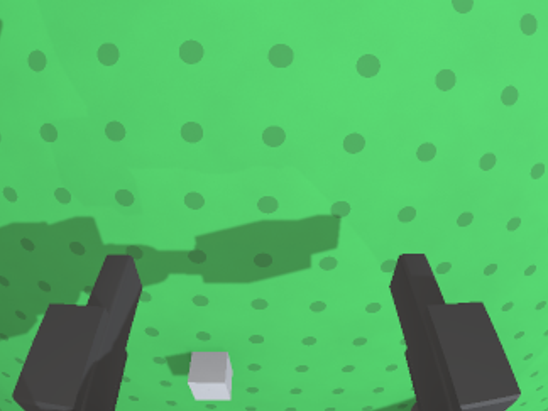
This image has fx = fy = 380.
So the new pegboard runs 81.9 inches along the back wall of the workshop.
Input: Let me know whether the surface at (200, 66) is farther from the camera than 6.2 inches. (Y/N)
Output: N
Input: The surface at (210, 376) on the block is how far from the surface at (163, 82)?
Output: 6.7 inches
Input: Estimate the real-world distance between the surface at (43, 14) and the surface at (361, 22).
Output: 4.8 inches
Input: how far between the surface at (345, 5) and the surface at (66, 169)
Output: 5.3 inches
